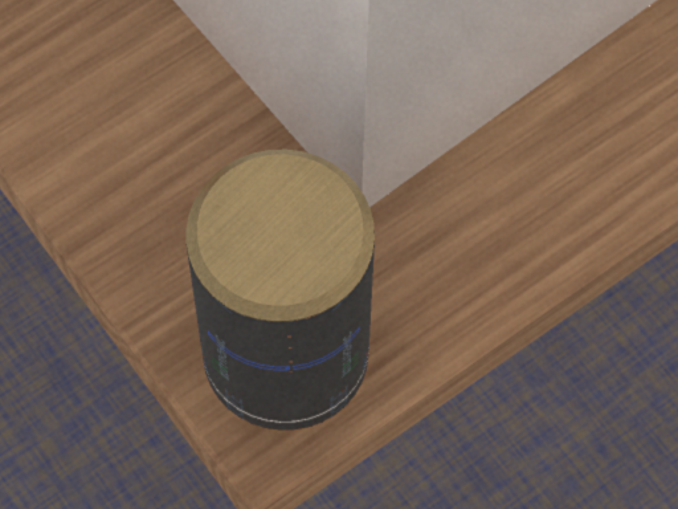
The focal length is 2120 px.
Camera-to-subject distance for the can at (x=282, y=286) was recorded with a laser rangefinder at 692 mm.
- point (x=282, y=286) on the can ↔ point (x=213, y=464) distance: 128 mm
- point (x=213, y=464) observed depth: 796 mm
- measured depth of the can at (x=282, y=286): 692 mm
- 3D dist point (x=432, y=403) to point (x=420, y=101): 119 mm
